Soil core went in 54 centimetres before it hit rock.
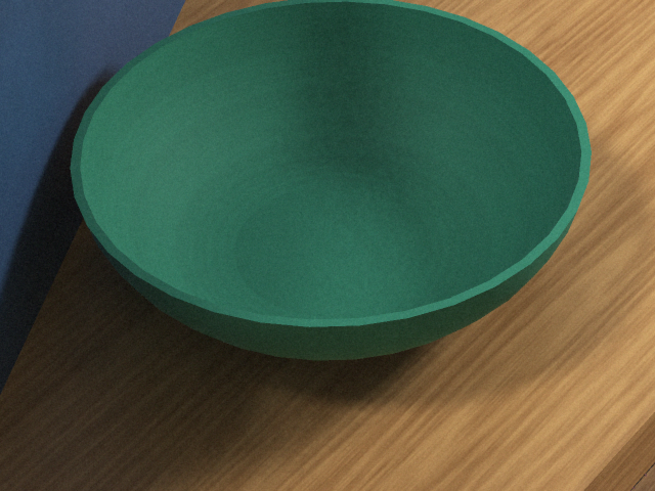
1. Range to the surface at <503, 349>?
60 centimetres
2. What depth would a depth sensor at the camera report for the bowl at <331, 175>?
65.6 centimetres
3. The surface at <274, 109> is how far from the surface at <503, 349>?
12.3 centimetres
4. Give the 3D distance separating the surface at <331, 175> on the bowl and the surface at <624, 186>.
9.7 centimetres
